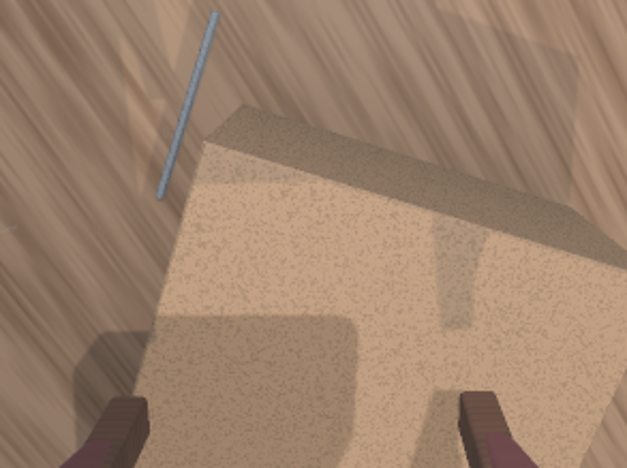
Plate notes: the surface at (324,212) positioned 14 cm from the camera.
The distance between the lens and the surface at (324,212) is 14 cm.
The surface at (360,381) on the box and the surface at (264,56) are 10.7 cm apart.
